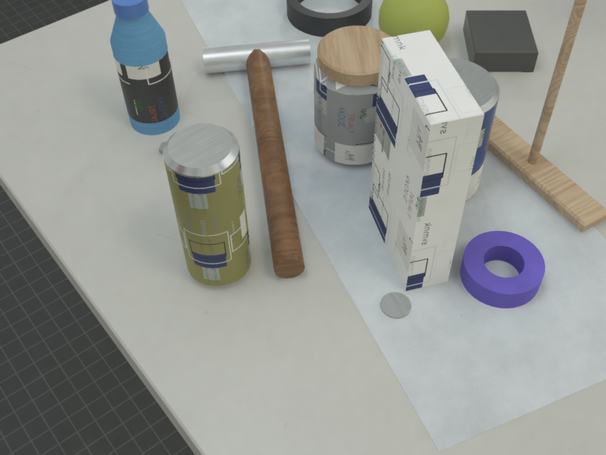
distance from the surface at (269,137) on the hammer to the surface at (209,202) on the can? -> Around 6.8 inches, point to point.
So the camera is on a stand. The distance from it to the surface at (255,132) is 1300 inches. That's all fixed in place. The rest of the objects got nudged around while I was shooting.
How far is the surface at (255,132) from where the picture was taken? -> Roughly 27.6 inches. The 1300 inches figure must have the wrong number or unit.
